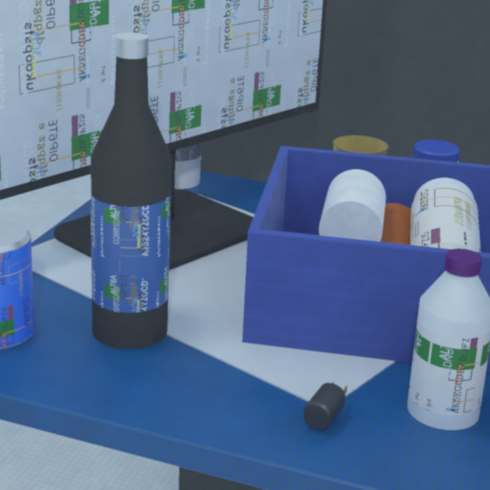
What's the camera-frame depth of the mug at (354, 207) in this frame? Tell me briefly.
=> That's 108.8 centimeters.
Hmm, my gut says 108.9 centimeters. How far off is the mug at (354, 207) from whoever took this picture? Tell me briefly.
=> I'd estimate 108.8 centimeters.
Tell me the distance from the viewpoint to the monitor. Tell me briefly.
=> The depth is 109.1 centimeters.
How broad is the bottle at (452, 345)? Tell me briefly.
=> That'd be about 6.2 centimeters.
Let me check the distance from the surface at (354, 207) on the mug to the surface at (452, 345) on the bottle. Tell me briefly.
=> Approximately 23 centimeters.
